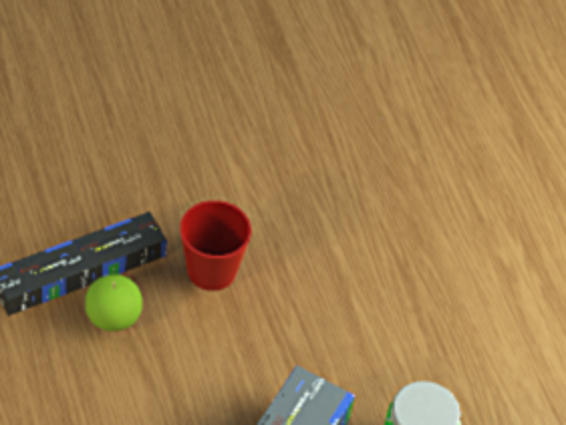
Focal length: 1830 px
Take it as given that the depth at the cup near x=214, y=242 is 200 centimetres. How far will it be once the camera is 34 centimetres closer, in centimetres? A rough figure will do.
166 centimetres.
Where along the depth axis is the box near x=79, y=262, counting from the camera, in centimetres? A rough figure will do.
Approx. 195 centimetres.
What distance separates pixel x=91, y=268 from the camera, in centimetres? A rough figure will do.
Approx. 195 centimetres.
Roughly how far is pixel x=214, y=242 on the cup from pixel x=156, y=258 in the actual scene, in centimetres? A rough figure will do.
Approx. 7 centimetres.
